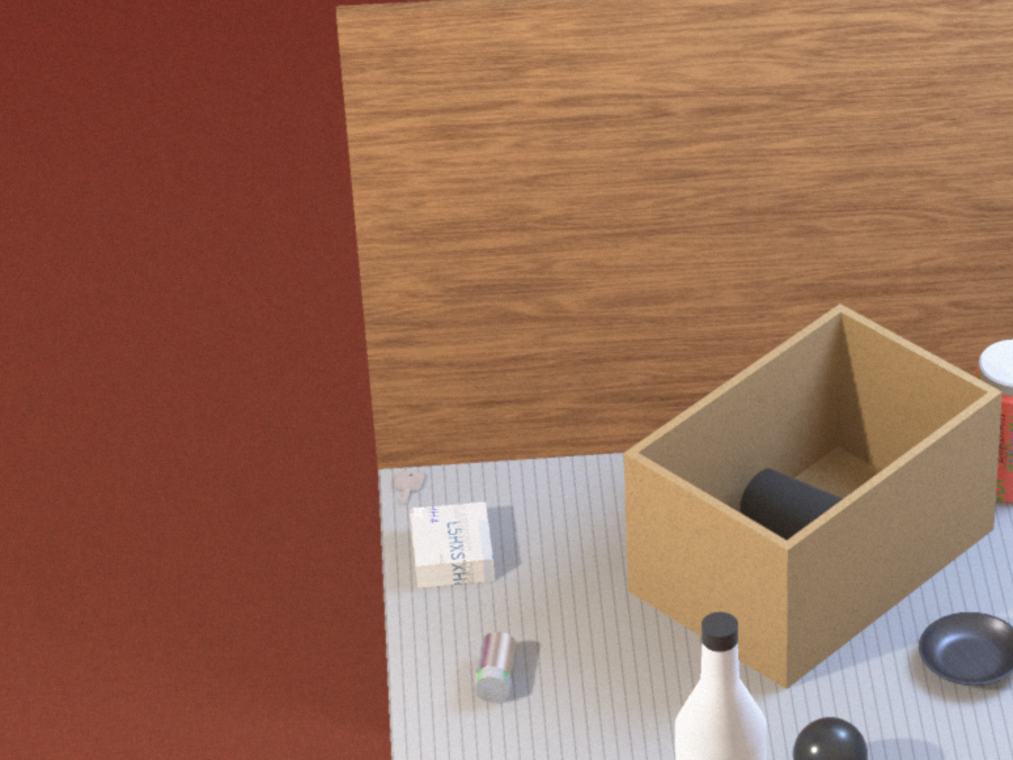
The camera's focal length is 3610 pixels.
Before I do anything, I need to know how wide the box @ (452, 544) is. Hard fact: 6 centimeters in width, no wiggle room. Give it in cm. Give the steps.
Actual size ≈ 6.0 cm (from the question)
There's nothing to calculate: the width is 6.0 cm.
